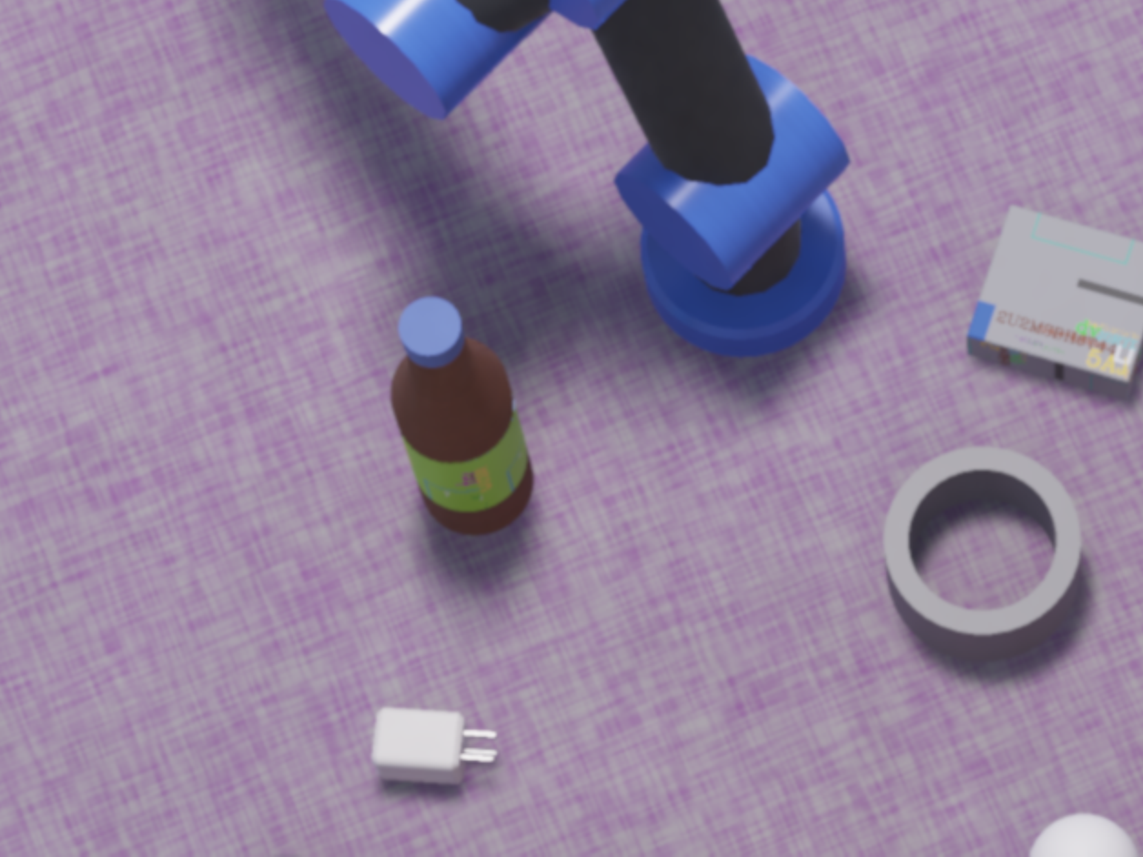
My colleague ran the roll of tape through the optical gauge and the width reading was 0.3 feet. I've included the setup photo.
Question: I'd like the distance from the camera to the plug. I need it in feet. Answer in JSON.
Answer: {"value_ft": 8}

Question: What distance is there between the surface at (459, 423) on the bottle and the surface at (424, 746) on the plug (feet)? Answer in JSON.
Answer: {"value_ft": 0.5}

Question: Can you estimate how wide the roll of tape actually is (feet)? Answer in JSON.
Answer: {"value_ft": 0.3}

